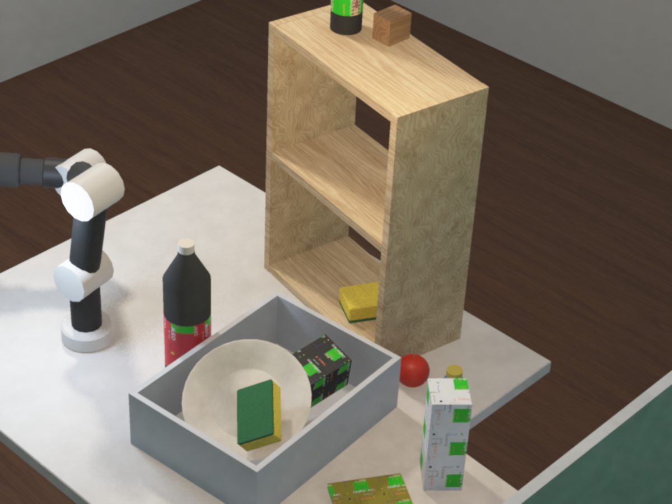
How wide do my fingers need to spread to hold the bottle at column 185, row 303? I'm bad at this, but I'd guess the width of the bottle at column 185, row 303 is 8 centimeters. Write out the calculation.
Depth ≈ 285.2 cm
Opposite edges: (163, 302), (210, 302)
Apparent size = 210 - 163 = 47 px
Focal length ≈ 1570 px
True size = depth × apparent size / focal length = 285.2 × 47 / 1570 = 8.5 cm
